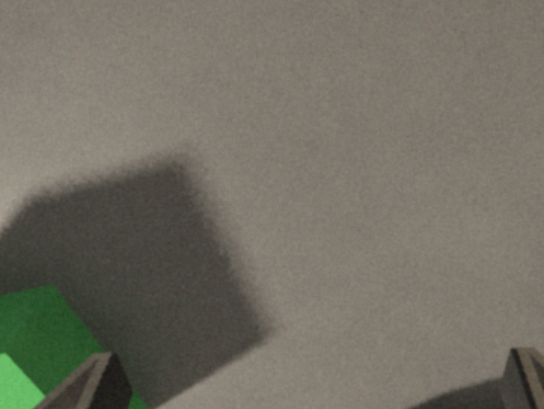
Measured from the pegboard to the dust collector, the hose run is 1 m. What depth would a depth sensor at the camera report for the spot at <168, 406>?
Approx. 0.23 m
